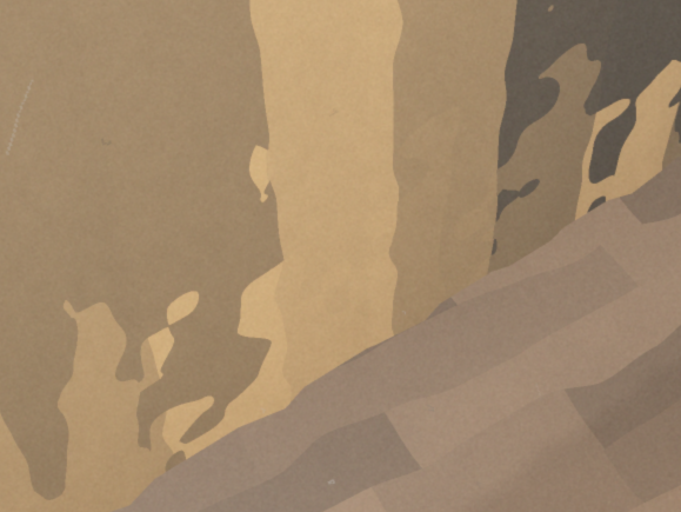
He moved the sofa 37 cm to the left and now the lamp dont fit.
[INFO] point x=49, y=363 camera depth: 30 cm
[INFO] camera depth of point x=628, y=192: 43 cm
